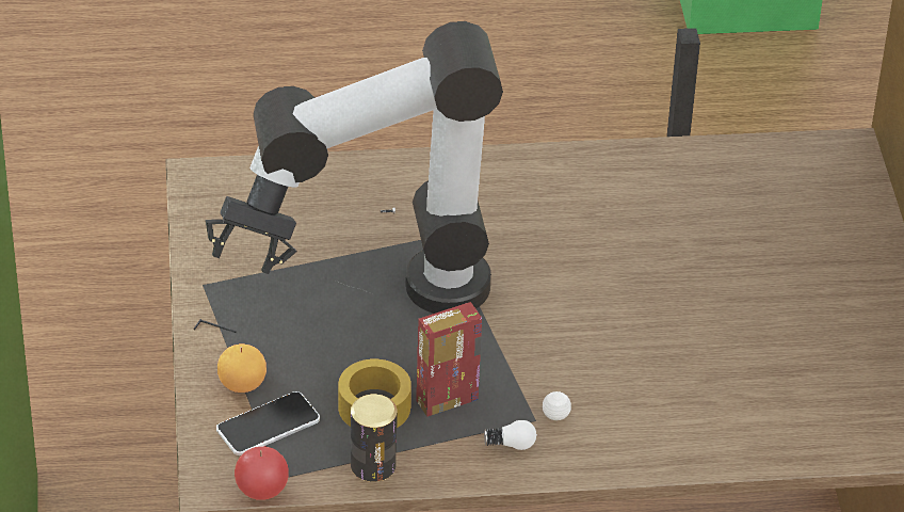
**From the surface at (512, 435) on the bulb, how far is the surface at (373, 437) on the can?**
Approximately 0.7 ft.

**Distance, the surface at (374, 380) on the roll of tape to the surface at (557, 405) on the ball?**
Roughly 0.9 ft.

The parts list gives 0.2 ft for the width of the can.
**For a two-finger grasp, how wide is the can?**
It's 0.2 ft, as stated.

